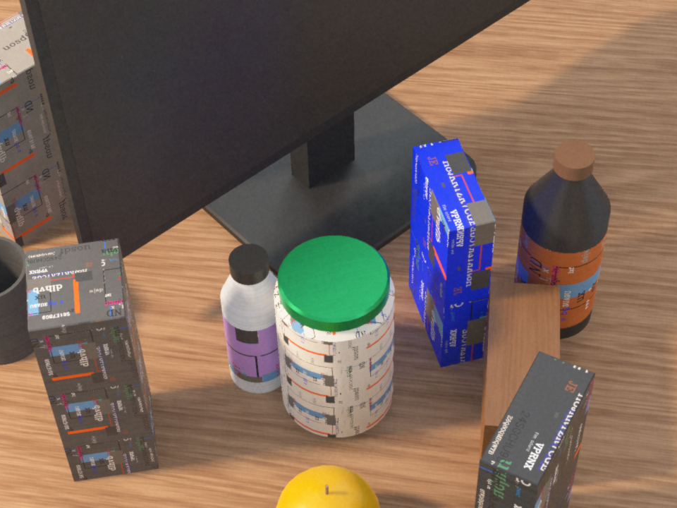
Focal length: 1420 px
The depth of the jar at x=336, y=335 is 102 centimeters.
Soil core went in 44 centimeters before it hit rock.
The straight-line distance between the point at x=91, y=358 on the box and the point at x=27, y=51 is 30 centimeters.
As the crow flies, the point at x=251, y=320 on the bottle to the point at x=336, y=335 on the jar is 9 centimeters.
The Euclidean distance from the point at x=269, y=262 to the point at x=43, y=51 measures 34 centimeters.
